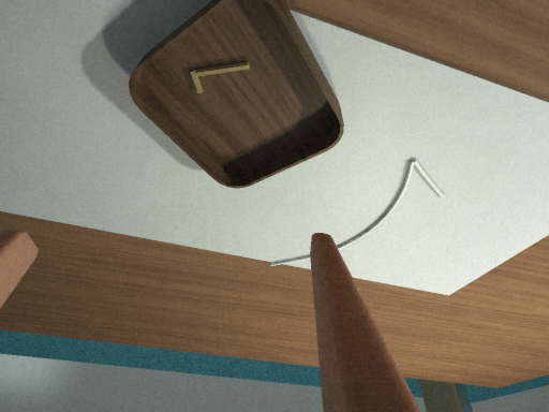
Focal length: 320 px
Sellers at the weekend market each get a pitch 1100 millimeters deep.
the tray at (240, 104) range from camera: 269 millimeters
